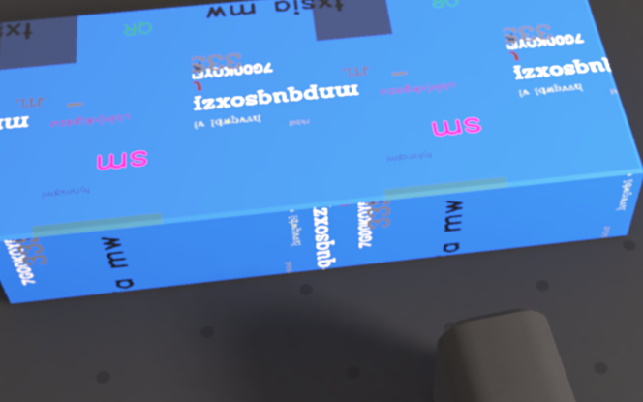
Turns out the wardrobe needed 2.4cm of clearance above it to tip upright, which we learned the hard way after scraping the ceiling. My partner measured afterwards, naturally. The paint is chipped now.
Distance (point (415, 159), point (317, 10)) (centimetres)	5.3
